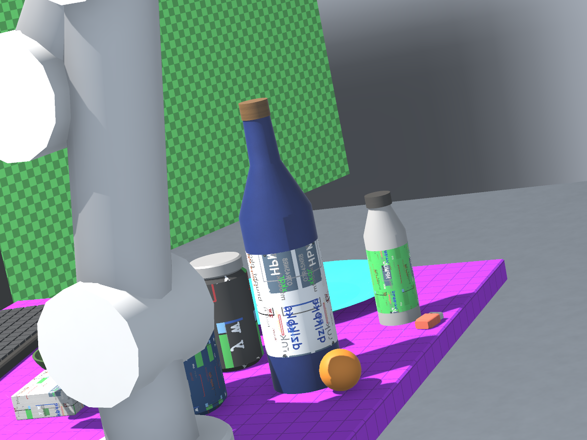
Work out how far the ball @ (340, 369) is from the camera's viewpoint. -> Approx. 1.43 m.
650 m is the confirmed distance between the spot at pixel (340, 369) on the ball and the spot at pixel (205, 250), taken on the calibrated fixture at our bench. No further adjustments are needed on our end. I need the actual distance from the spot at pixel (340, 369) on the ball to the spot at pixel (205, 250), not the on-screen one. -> Roughly 4.88 m. The 650 m figure must have the wrong number or unit.
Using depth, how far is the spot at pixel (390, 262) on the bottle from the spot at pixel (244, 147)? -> Approx. 5.23 m.
